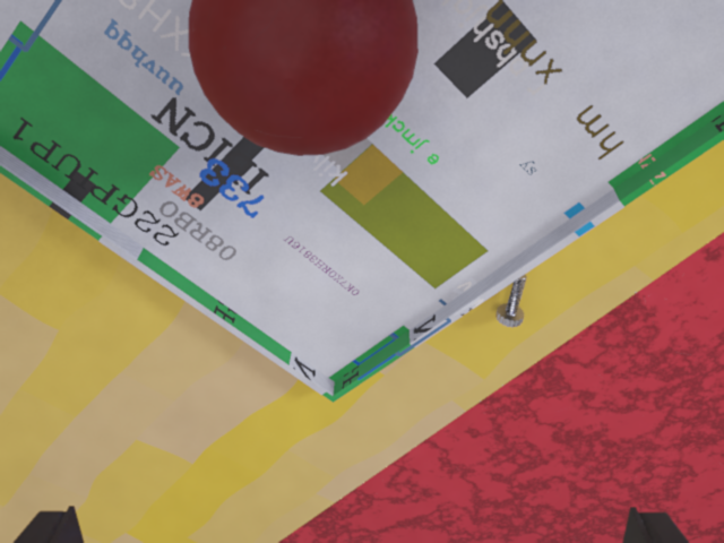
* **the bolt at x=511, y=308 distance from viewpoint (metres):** 0.293
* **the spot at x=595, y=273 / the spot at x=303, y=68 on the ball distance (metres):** 0.173
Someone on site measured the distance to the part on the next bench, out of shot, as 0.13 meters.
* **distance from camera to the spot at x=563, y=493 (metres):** 1.379
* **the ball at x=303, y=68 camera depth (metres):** 0.171
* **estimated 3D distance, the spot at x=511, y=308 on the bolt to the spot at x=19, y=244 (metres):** 0.216
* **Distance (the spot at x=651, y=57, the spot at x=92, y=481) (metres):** 0.366
